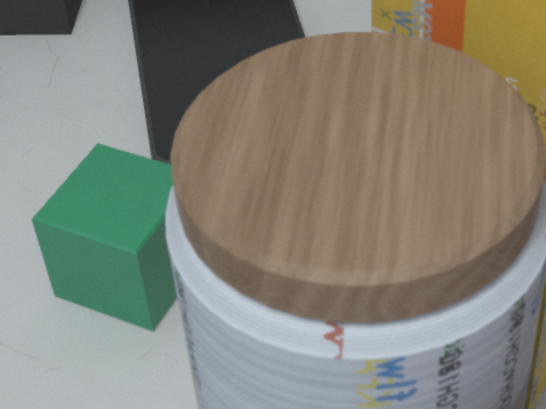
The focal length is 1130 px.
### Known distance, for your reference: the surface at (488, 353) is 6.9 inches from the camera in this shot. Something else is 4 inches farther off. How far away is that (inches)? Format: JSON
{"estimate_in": 10.9}

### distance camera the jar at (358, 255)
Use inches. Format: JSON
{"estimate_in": 6.3}

